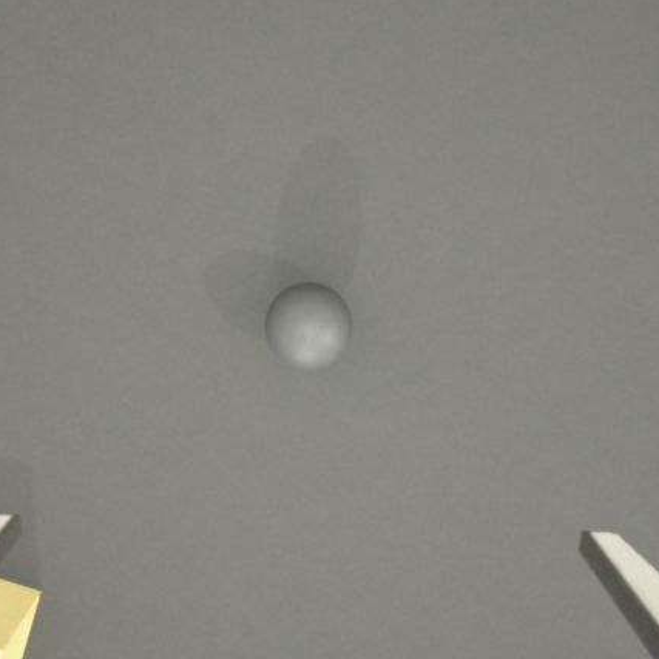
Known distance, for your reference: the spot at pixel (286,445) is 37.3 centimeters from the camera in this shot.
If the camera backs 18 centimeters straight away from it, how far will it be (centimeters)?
55.3
